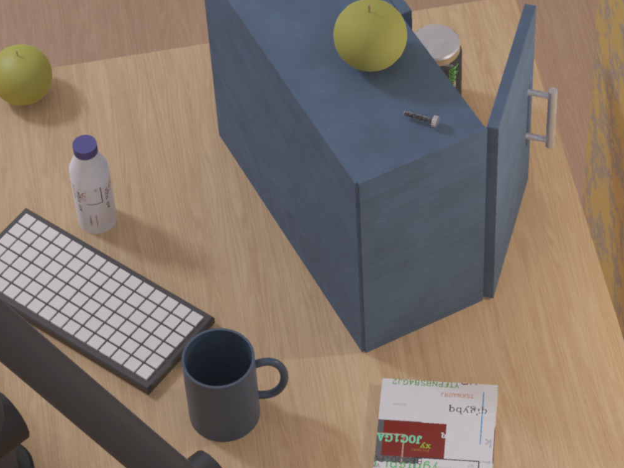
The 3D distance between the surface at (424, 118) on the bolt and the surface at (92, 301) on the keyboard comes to 0.5 m.
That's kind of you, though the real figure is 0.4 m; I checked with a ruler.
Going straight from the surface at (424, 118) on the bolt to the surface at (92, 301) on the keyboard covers 0.4 m.
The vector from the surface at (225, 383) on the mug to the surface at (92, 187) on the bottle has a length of 0.2 m.
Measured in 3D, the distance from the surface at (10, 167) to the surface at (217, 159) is 0.2 m.
